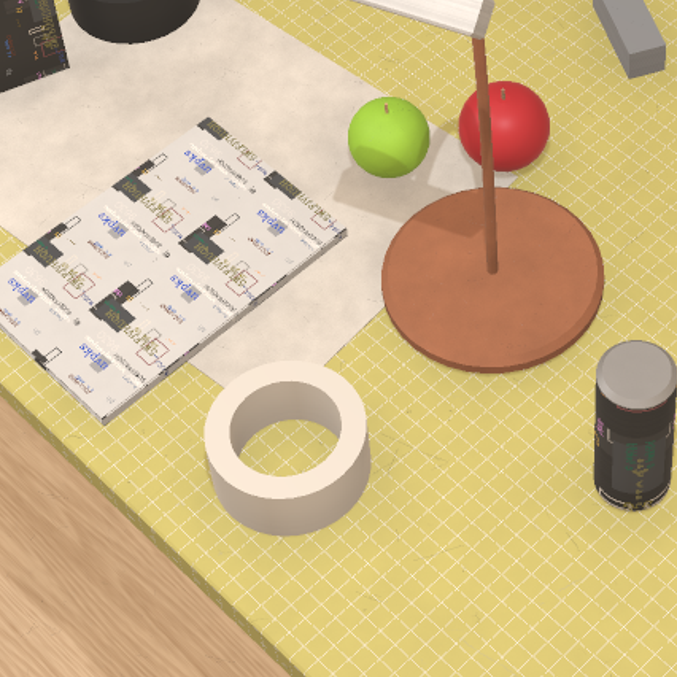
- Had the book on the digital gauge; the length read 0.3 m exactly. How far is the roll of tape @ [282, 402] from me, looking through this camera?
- about 2.05 m
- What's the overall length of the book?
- 0.3 m
